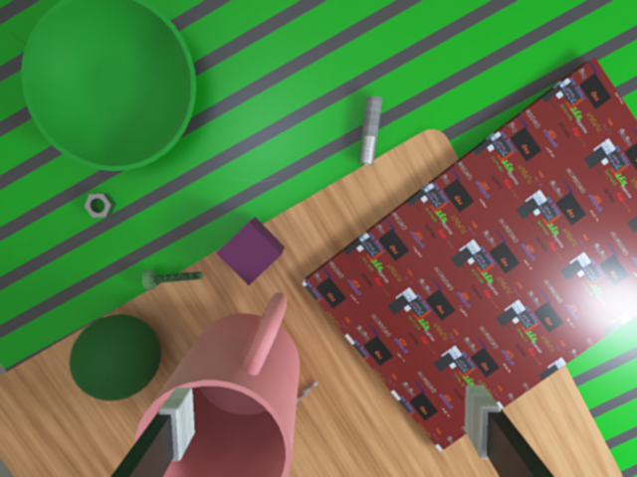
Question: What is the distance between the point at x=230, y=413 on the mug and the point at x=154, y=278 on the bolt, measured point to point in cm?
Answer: 11.6 centimetres

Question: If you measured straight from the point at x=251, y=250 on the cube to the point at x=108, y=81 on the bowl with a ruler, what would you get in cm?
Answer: 14.9 centimetres

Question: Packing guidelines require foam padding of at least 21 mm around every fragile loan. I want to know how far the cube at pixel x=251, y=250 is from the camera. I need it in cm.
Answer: 28.7 centimetres

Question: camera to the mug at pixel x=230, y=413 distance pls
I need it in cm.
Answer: 33.1 centimetres

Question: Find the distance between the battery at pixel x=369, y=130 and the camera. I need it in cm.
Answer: 29.4 centimetres

